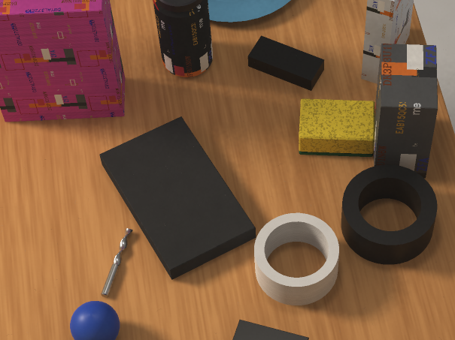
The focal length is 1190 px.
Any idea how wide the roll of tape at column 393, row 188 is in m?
0.11 metres
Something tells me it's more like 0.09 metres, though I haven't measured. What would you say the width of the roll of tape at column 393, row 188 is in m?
0.11 metres
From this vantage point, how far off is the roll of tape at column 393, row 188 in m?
1.47 metres
